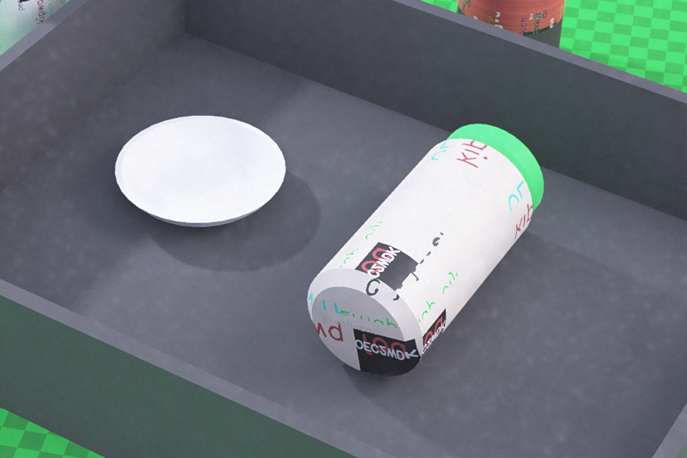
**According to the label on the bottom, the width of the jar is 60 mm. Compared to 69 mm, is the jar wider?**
no

